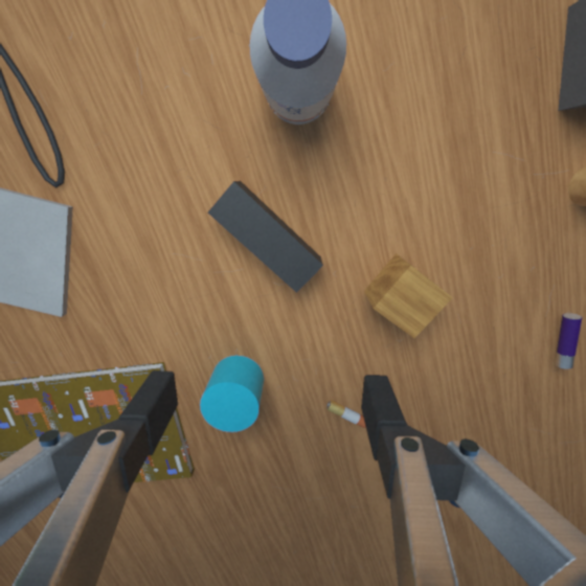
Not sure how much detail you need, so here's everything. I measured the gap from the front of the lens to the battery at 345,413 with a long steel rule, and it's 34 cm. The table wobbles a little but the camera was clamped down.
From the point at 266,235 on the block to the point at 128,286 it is 14.2 cm.
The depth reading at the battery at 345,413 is 34 cm.
